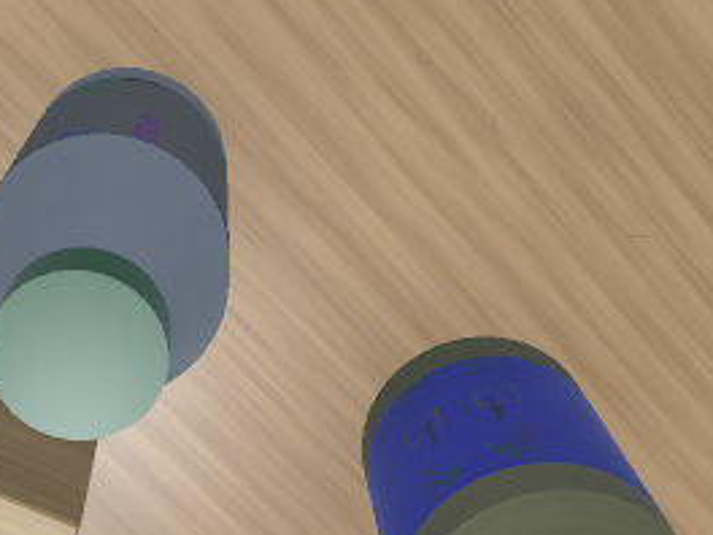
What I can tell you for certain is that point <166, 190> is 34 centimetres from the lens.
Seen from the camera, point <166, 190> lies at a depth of 34 centimetres.
